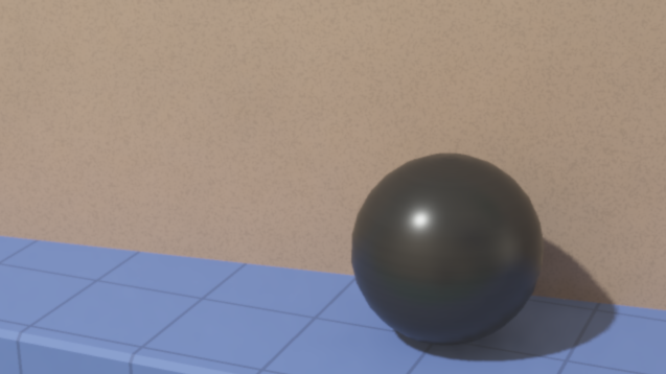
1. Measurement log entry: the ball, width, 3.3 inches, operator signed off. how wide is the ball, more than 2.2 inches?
yes
